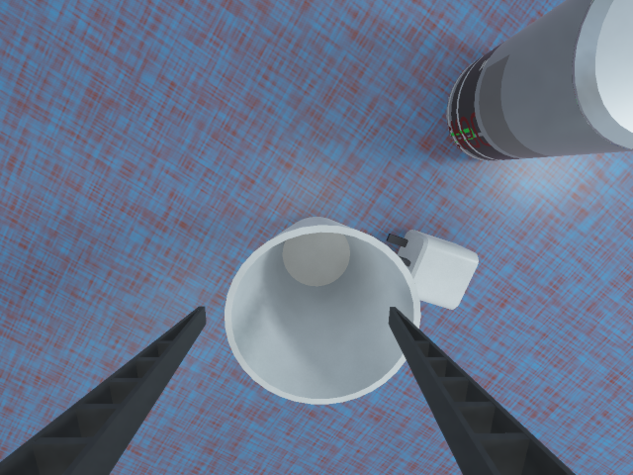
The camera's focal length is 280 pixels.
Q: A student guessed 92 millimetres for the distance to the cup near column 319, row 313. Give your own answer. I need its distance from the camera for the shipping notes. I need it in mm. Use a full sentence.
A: The depth at the cup near column 319, row 313 is 198 millimetres.
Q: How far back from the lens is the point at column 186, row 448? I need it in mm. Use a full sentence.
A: The depth at the point at column 186, row 448 is 270 millimetres.
